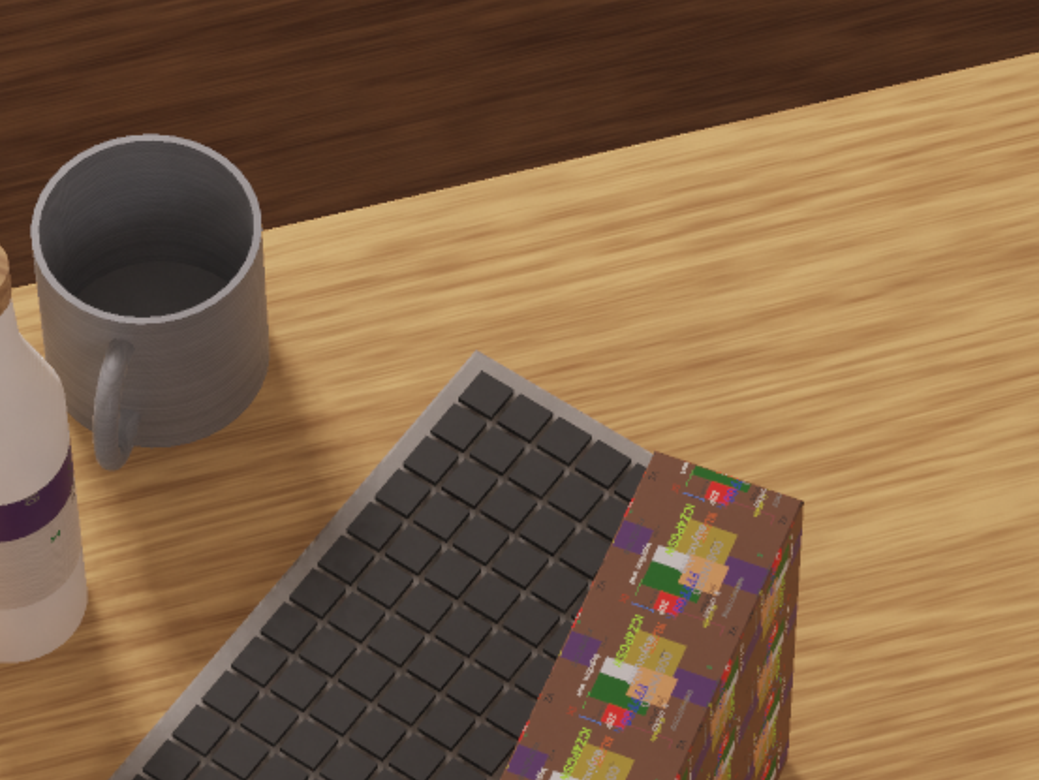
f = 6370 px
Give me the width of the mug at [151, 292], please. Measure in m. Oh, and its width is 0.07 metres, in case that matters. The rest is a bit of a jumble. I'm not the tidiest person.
0.07 metres
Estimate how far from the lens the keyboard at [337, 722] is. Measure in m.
1.94 metres
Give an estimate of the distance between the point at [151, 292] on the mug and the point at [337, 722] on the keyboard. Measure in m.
0.18 metres
